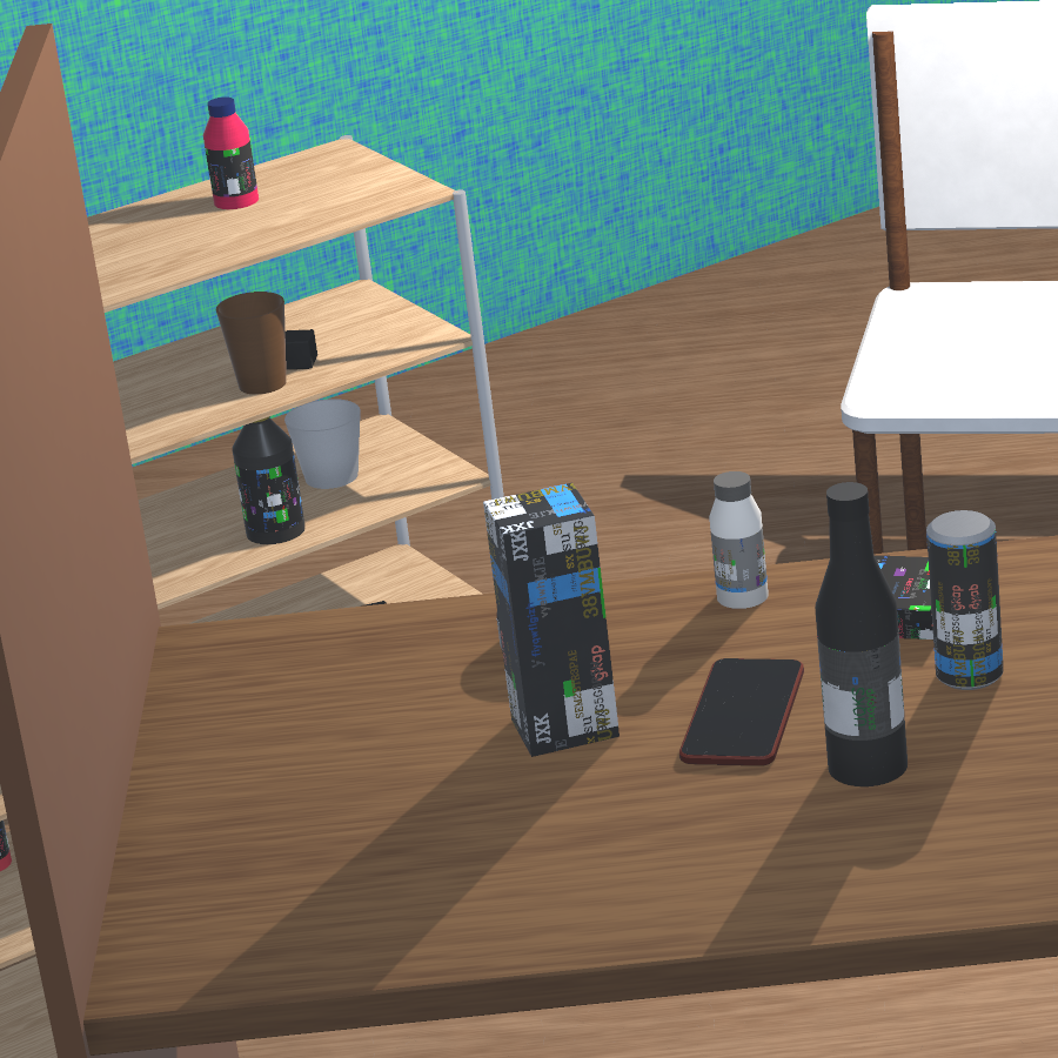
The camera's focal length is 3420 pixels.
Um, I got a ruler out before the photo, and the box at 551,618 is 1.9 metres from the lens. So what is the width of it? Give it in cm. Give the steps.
Distance ≈ 190.0 cm (given)
Edges: (500, 626), (604, 613)
Span in the image = √((604 - 500)² + (626 - 613)²) = 105 px
True span = distance · span in the image / focal length = 190.0 · 105 / 3420 = 5.8 cm
